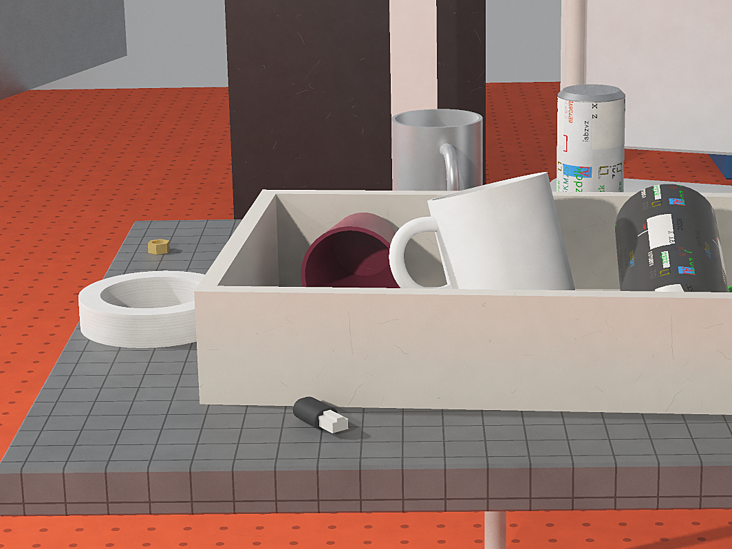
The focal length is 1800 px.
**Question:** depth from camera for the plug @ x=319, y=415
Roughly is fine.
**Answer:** 1.09 meters

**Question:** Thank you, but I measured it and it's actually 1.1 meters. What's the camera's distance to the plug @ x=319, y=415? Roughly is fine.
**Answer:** 1.1 meters

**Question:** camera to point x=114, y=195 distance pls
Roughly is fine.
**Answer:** 4.45 meters

